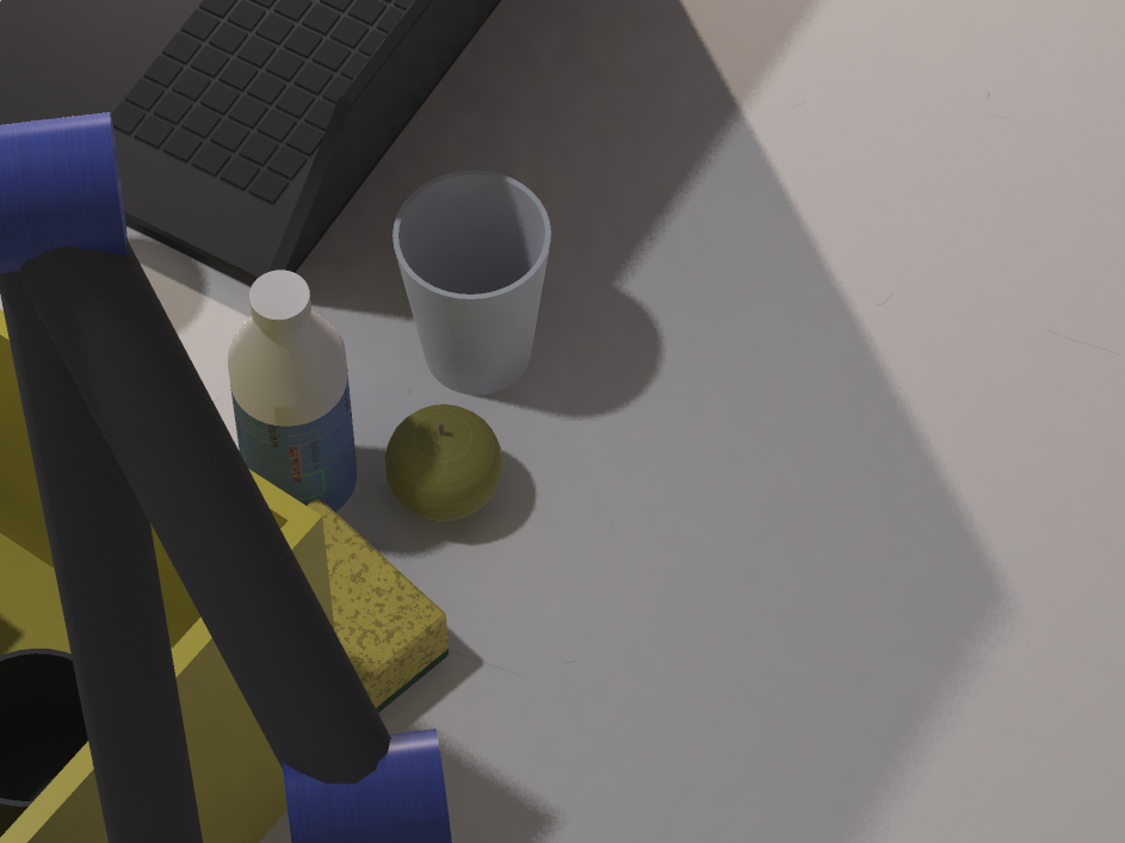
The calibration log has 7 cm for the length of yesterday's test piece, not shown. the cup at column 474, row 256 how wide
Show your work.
Distance ≈ 225.6 cm
Edges: (409, 300), (546, 262)
Apparent size = √((546 − 409)² + (300 − 262)²) = 142 px
Focal length ≈ 4350 px
Physical size = distance × apparent size ÷ focal length = 225.6 × 142 ÷ 4350 = 7.4 cm
